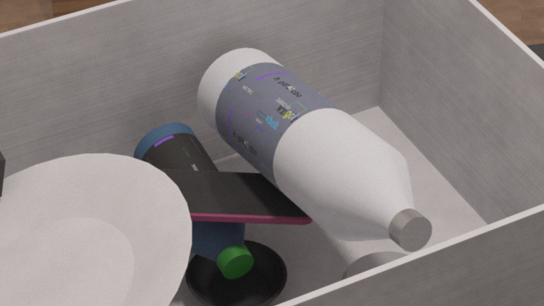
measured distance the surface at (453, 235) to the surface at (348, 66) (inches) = 8.3
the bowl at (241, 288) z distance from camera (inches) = 51.7
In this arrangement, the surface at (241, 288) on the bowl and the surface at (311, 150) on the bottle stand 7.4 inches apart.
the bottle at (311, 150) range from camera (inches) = 46.8
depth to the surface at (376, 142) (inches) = 46.3
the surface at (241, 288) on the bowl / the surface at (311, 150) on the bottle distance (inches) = 7.4
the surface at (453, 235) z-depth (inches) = 54.1
